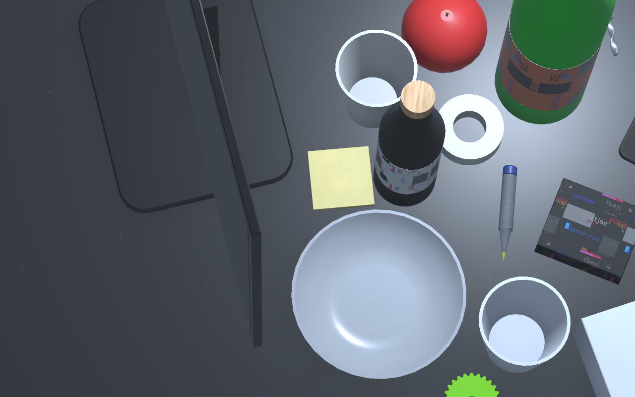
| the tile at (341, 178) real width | 0.06 m. |
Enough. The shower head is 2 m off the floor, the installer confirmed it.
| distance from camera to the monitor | 2.47 m. |
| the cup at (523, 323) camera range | 2.42 m. |
